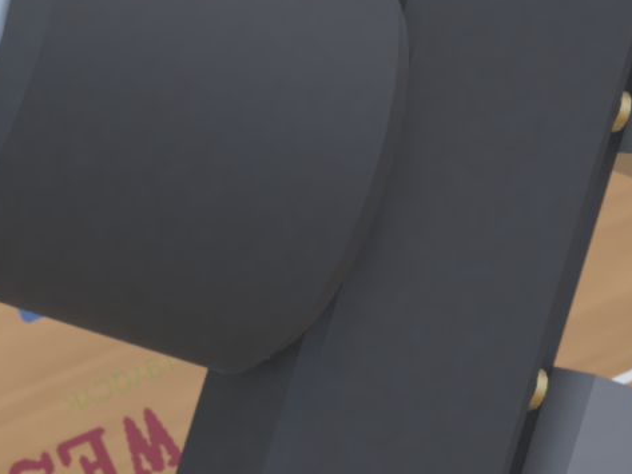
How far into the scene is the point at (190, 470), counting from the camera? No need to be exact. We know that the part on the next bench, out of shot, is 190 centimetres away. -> Roughly 40 centimetres from the viewpoint.
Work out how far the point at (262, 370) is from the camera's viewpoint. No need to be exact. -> That's 39 centimetres.
